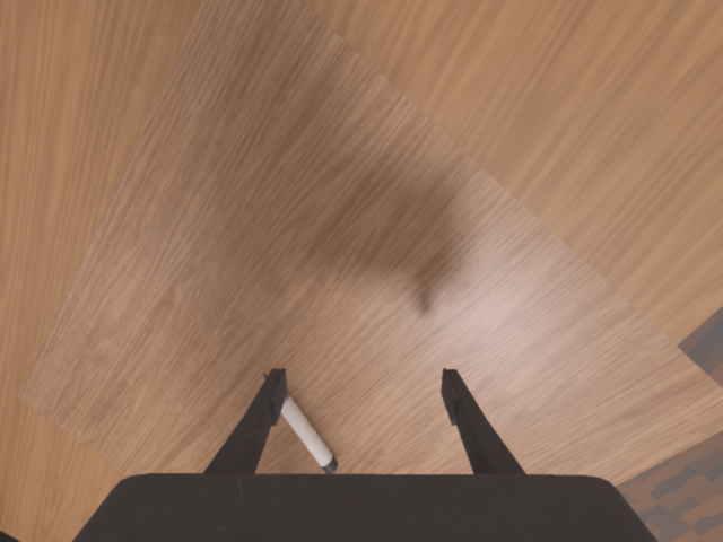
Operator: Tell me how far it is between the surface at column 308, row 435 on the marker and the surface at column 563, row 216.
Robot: 221 mm
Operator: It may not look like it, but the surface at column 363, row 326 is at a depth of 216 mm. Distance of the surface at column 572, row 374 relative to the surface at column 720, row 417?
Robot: 88 mm
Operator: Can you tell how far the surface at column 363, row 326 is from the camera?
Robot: 216 mm
